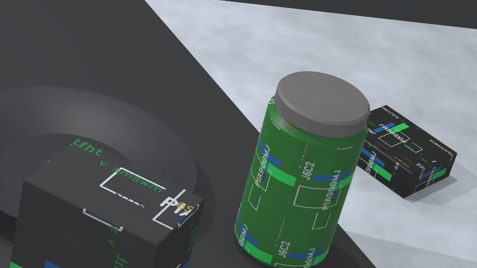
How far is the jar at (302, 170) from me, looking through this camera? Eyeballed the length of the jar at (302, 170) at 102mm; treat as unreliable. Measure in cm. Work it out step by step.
Actual size ≈ 15.7 cm
Edges: (275, 267), (330, 75)
Apparent size = √((330 - 275)² + (267 - 75)²) = 200 px
Focal length ≈ 1290 px
Depth = focal length × actual size / apparent size = 1290 × 15.7 / 200 = 101.3 cm
